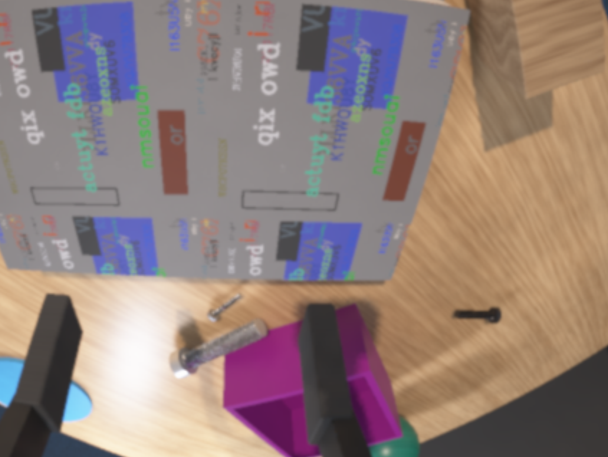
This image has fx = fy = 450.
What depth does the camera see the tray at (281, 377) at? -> The camera depth at the tray at (281, 377) is 24.2 centimeters.
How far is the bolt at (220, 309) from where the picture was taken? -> Seen from the camera, the bolt at (220, 309) lies at a depth of 24.6 centimeters.
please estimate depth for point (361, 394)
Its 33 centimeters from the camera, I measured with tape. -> The depth of point (361, 394) is 33 centimeters.
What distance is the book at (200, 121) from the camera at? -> The z-distance from the camera to the book at (200, 121) is 15.1 centimeters.
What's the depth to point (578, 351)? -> The distance between the lens and point (578, 351) is 35.2 centimeters.
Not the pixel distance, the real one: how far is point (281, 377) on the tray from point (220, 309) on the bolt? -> In the real scene, point (281, 377) on the tray and point (220, 309) on the bolt are separated by 5.1 centimeters, point to point.
